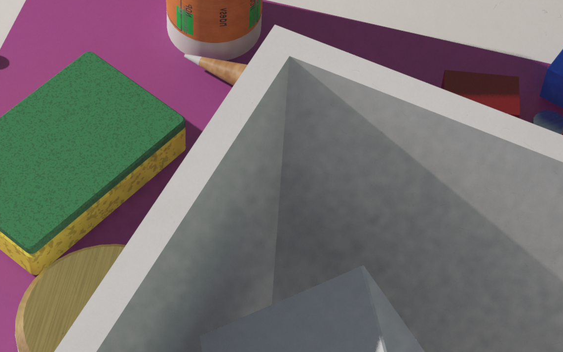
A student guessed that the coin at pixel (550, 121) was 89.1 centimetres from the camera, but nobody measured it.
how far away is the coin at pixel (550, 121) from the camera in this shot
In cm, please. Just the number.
76.1
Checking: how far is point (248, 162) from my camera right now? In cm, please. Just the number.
49.1
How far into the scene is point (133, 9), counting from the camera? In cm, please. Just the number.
80
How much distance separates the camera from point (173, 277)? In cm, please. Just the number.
46
